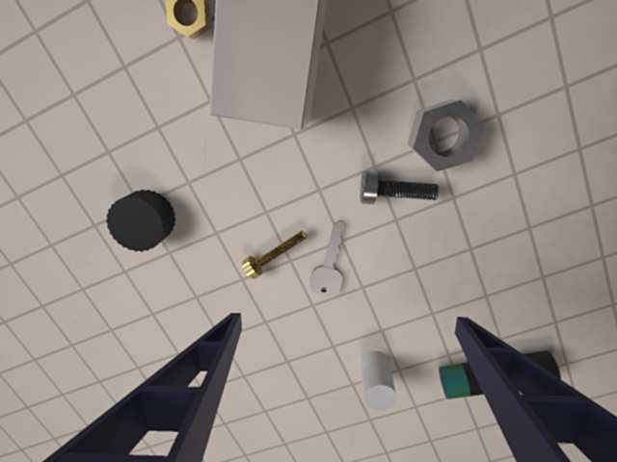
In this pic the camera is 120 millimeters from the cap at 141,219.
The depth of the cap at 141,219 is 120 millimeters.
